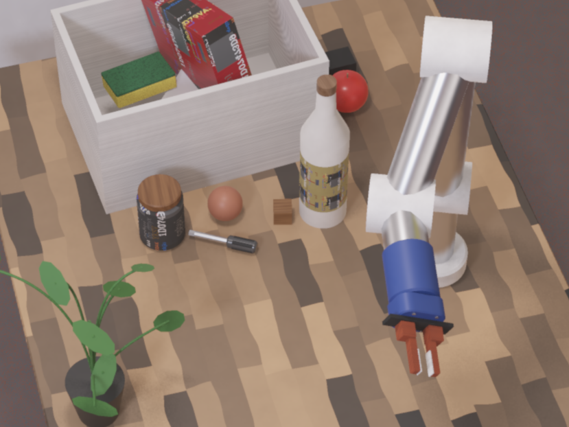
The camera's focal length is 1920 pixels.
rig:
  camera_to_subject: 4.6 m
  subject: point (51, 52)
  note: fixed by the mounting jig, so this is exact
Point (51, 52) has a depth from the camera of 4.6 m.
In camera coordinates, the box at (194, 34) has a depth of 3.75 m.
